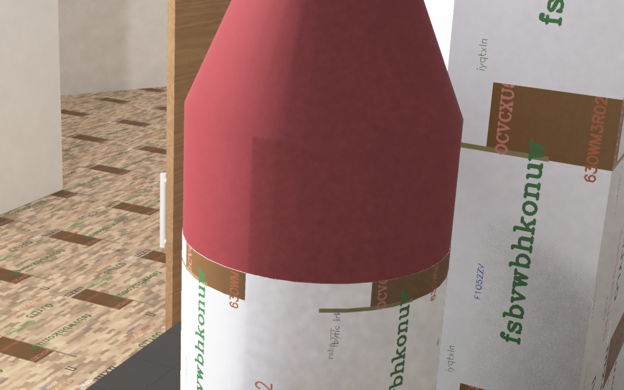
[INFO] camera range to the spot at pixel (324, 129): 23.1cm
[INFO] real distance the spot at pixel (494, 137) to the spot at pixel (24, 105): 236.7cm
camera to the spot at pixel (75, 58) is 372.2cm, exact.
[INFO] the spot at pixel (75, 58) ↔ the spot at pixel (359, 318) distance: 364.5cm
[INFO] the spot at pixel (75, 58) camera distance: 372.2cm
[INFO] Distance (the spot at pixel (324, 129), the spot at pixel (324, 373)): 6.2cm
